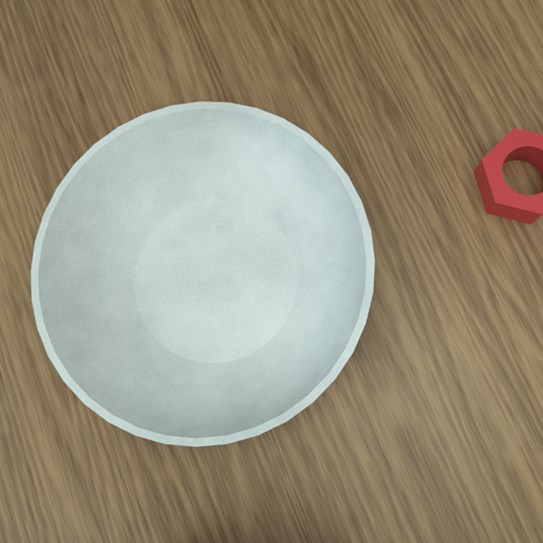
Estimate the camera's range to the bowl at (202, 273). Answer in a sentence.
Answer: I'd estimate 27.9 centimeters.
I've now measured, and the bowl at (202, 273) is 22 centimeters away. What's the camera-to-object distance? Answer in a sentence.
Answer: You said it's 22 centimeters.
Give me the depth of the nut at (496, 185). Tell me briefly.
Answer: Depth: 20.4 centimeters.
